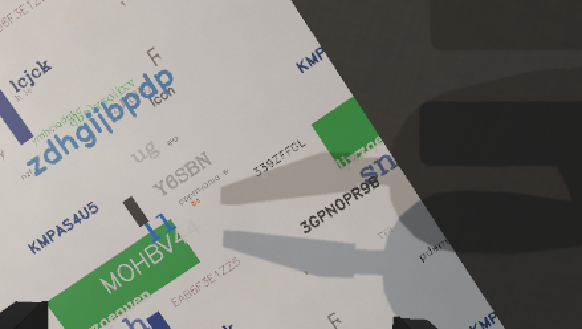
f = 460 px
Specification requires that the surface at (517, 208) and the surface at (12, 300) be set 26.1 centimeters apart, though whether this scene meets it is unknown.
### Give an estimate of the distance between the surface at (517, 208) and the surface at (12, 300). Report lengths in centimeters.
approx. 20.9 centimeters

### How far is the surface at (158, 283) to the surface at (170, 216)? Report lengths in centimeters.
approx. 2.8 centimeters

